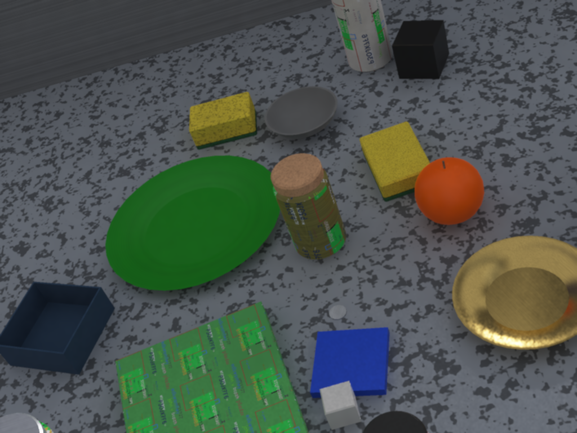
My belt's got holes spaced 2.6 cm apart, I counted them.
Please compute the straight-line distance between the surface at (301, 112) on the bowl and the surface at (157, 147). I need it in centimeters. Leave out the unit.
22
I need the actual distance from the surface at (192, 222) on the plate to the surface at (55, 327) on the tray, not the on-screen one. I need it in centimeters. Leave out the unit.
21.4
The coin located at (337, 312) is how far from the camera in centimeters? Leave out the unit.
93.9
